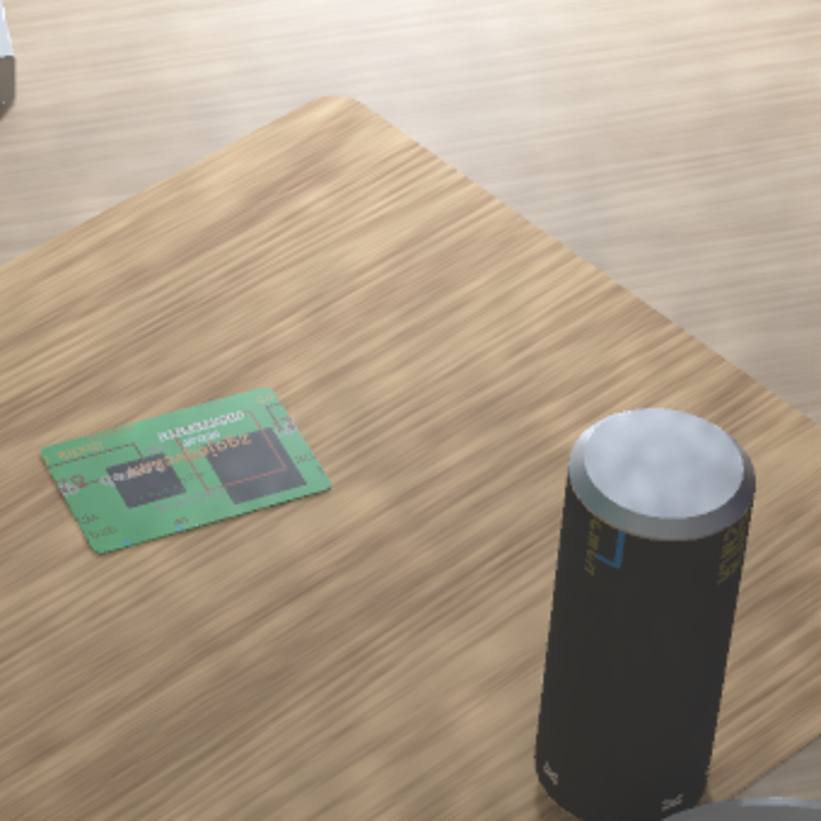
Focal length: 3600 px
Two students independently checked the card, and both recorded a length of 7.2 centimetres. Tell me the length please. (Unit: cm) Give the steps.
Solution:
True size: about 7.2 cm (given)
There's nothing to calculate: the length is 7.2 cm.
